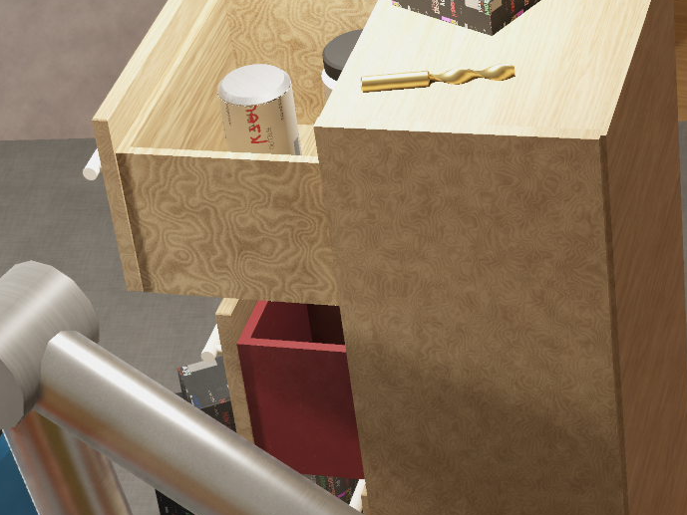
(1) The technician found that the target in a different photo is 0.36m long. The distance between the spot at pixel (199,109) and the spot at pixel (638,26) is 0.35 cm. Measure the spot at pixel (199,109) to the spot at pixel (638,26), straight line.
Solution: It looks closer to 0.35m, so I'd double-check that 0.35 cm.
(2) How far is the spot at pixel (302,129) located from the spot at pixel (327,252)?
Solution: It comes to 0.24m.
